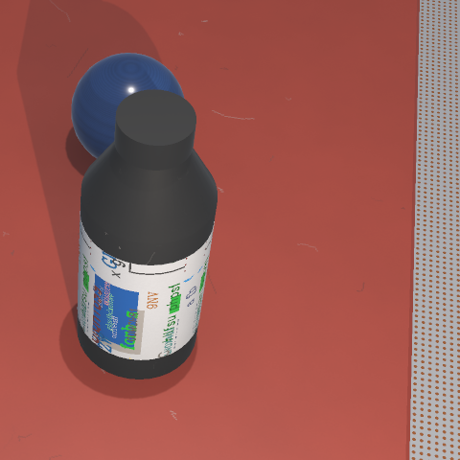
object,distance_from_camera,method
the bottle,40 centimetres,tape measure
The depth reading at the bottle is 40 centimetres.
